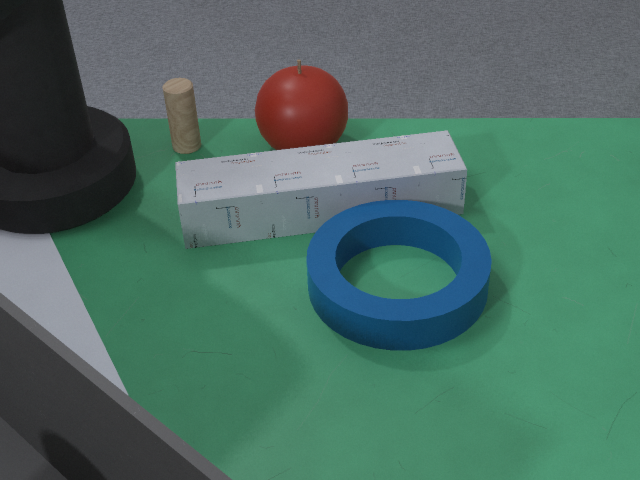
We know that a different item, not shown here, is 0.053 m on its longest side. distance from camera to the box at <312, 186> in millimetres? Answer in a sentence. The camera sees the box at <312, 186> at a depth of 568 mm.
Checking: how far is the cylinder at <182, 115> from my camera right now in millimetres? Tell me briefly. The depth at the cylinder at <182, 115> is 646 mm.
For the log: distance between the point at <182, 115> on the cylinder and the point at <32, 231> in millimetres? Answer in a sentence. Measured point to point, the point at <182, 115> on the cylinder and the point at <32, 231> are 135 mm apart.
